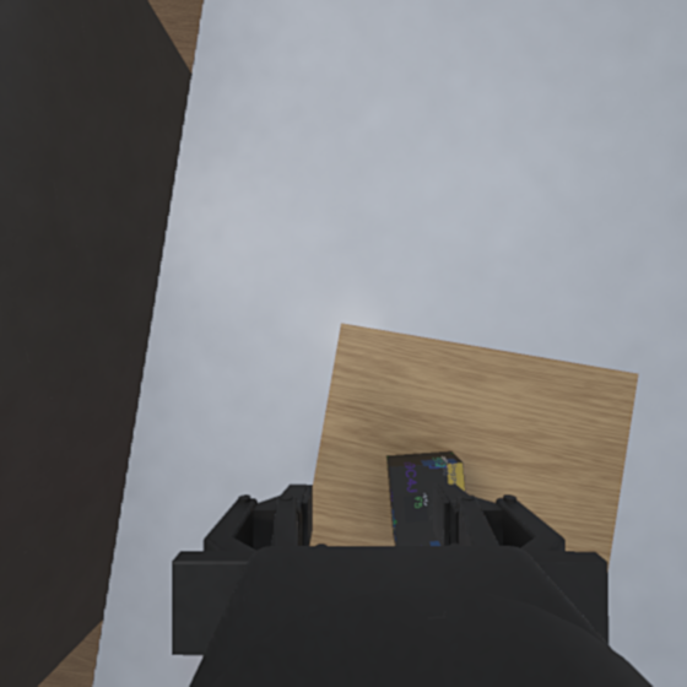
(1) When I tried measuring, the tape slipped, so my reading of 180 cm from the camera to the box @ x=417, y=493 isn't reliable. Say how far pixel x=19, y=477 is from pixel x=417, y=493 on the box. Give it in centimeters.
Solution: 51
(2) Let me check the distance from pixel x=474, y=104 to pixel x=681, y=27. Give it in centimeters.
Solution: 25
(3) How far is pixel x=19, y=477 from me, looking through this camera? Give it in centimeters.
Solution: 49
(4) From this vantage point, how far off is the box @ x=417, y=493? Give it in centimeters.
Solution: 39
